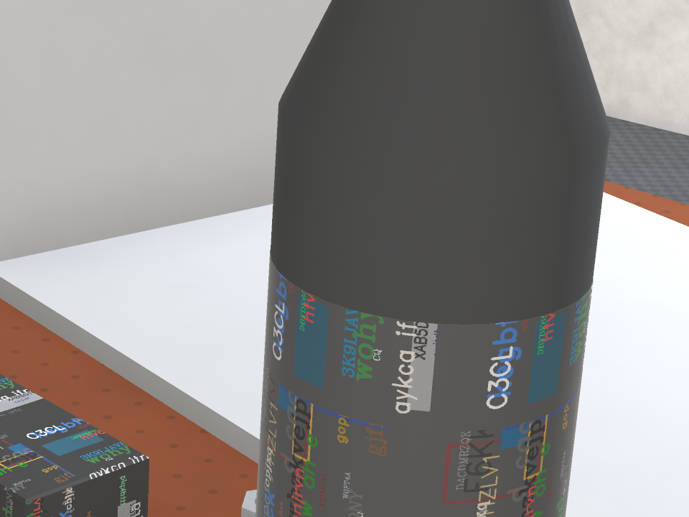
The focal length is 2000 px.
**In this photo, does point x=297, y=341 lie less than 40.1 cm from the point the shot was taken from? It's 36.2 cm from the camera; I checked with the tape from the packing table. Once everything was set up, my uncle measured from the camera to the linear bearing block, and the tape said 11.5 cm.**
yes

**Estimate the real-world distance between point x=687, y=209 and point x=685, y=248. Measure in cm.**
I get 6.6 cm.

